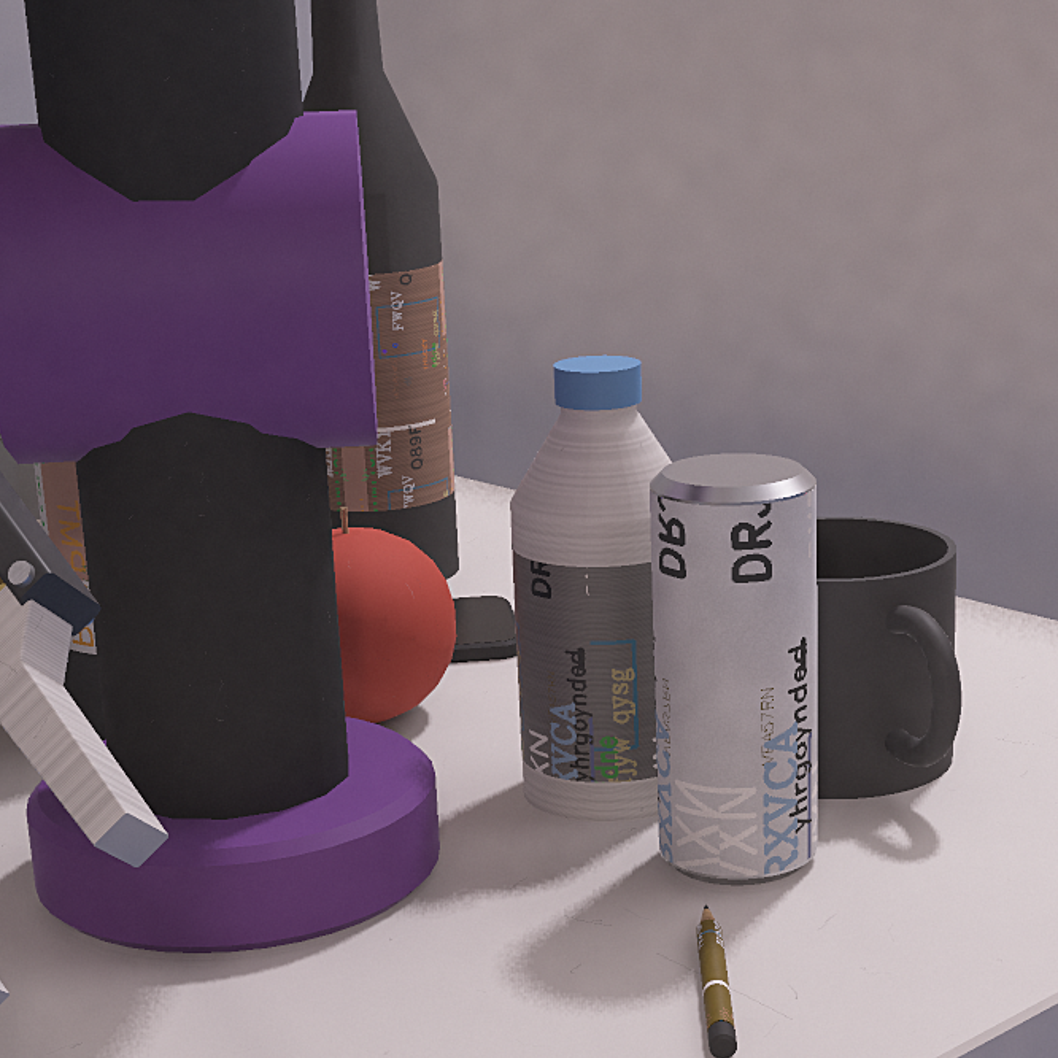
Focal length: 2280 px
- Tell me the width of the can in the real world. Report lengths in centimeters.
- Approx. 5.1 cm
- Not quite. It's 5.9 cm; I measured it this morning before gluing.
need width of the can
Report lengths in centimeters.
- 5.9 cm
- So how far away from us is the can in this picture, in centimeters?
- Approx. 82.5 cm
